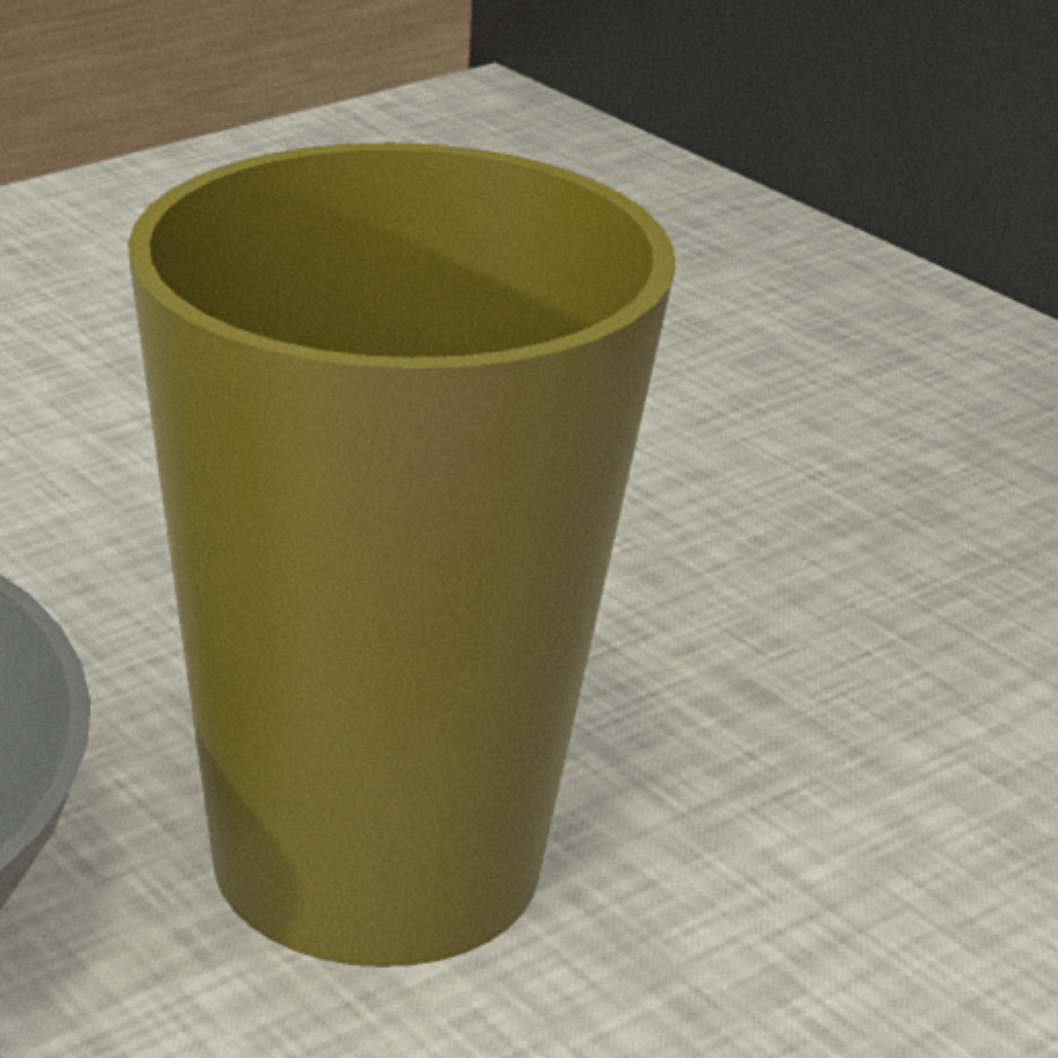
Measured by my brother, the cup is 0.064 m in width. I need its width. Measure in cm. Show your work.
Physical size ≈ 6.4 cm (from the question)
Answer: 6.4 cm
